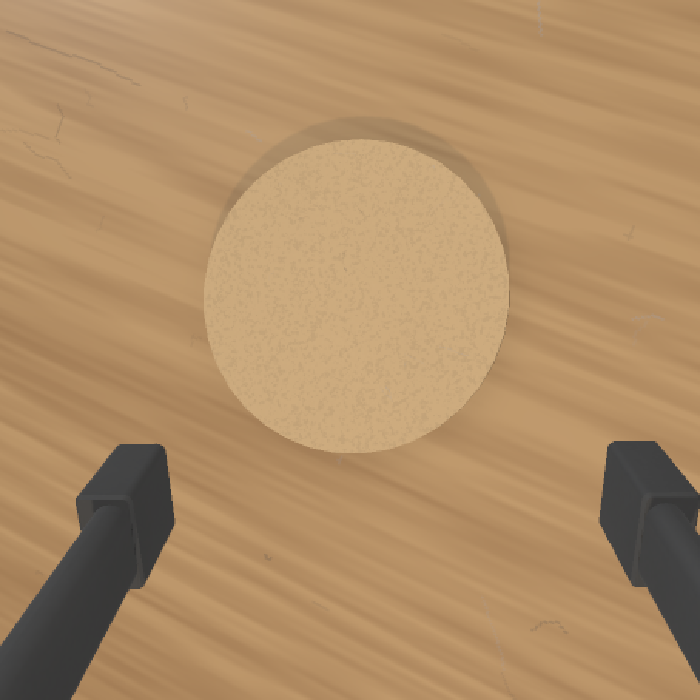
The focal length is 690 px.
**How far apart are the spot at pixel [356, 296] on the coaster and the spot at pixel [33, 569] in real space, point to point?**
Around 0.14 metres.

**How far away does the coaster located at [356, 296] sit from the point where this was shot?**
Around 0.198 metres.

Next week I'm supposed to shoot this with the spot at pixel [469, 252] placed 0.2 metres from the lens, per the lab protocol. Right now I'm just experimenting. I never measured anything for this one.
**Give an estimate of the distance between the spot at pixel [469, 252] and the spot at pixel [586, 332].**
Around 0.039 metres.

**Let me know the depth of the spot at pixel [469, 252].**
Around 0.191 metres.

